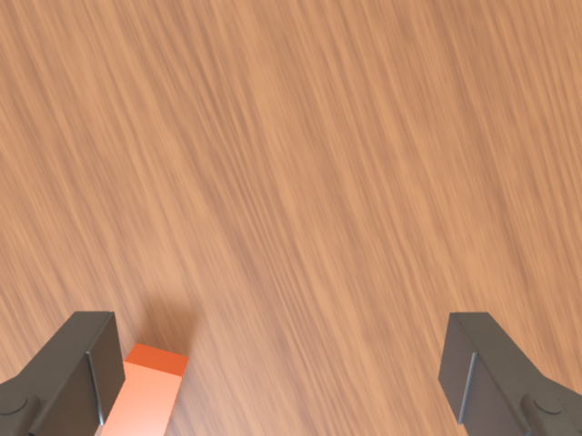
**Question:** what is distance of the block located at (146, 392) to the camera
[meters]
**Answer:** 0.223 m

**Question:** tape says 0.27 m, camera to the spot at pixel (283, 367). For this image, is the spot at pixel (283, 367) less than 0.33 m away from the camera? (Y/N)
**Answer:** Y

